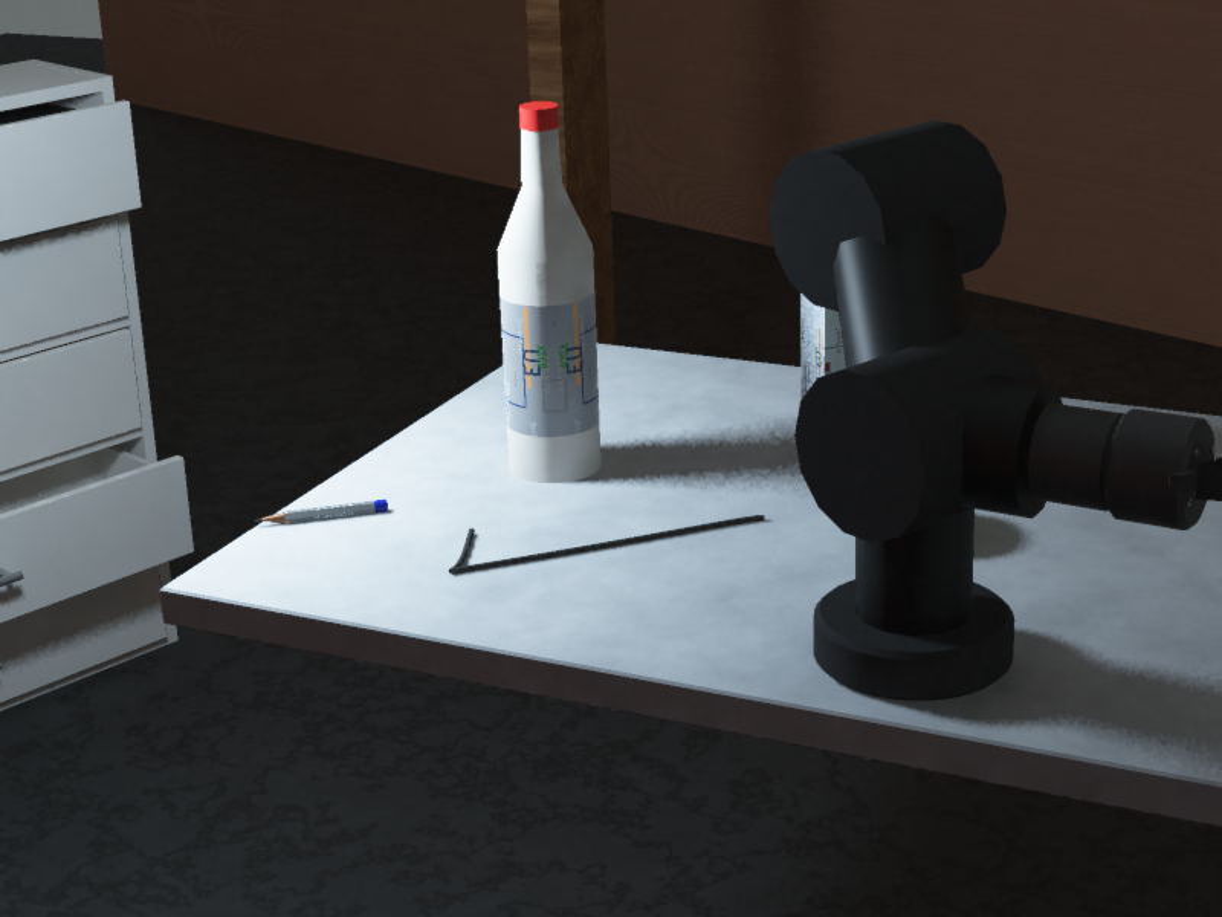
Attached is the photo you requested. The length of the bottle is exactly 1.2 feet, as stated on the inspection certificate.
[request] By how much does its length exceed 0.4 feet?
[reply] It works out to 0.8 feet.
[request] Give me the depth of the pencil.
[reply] That's 6.7 feet.
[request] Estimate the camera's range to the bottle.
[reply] 6.7 feet.
